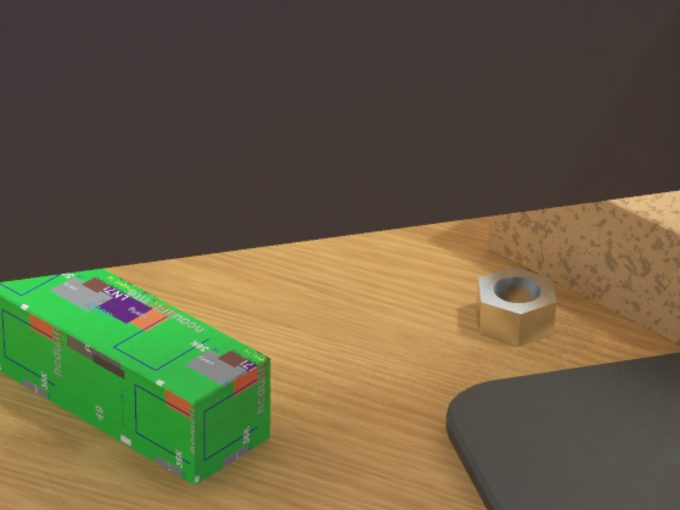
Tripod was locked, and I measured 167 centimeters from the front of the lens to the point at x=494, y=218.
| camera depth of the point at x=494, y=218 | 167 centimeters. |
